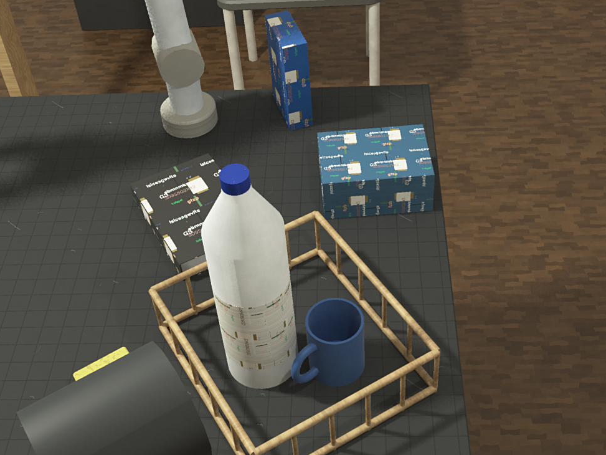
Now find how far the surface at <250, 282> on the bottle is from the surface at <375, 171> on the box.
357 mm.
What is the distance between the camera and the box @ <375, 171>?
1233 mm.
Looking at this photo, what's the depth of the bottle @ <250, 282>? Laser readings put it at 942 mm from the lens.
942 mm.
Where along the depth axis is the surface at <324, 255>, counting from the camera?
1213 mm.
